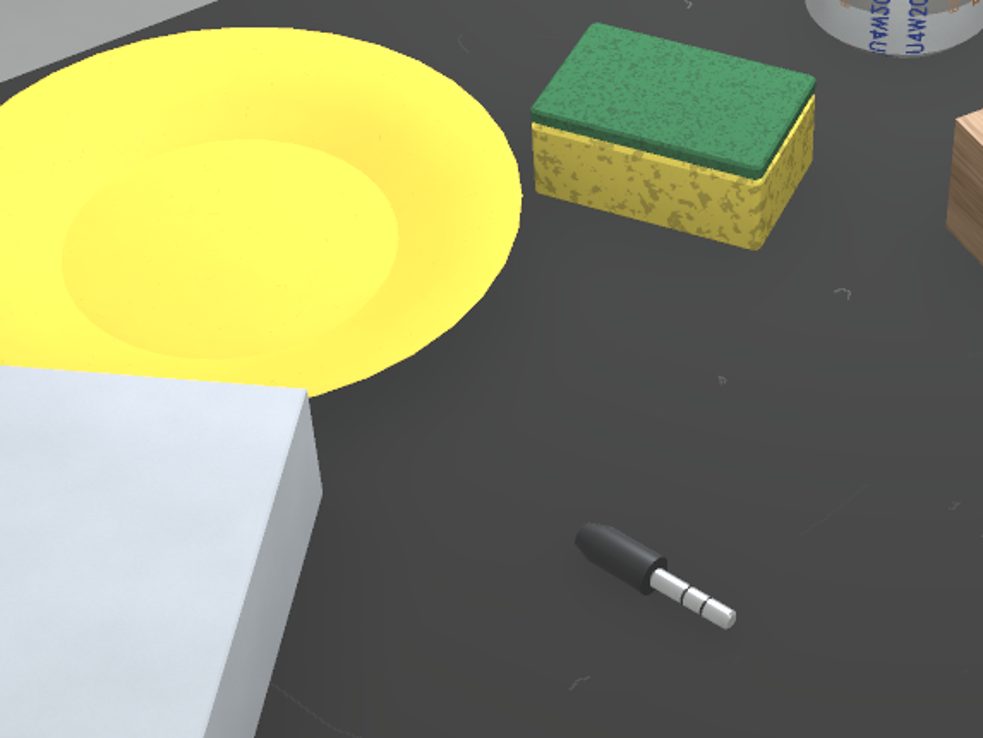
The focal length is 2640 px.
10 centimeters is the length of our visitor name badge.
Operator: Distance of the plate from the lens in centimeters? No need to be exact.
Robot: 92
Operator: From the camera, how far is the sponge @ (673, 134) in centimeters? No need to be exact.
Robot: 90
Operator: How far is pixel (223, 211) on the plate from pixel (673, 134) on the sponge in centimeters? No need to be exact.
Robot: 16
